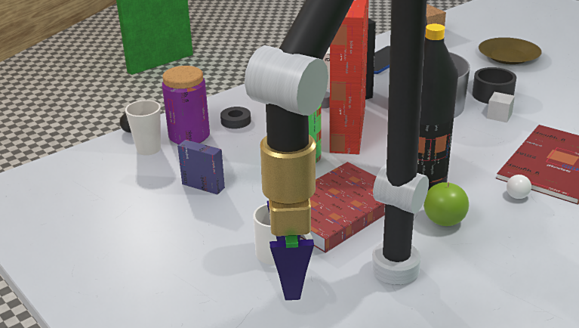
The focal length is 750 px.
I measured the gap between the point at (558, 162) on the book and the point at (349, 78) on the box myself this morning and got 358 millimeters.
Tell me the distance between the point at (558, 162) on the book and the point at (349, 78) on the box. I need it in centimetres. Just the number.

35.8

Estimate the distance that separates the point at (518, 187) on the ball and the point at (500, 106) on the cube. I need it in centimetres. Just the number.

25.2

